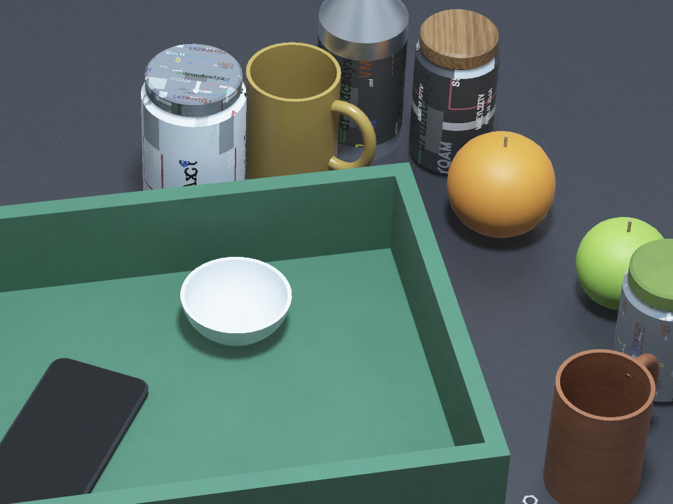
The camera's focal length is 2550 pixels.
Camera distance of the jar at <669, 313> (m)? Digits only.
1.76
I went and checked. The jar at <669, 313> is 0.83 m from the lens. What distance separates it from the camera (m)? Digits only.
0.83
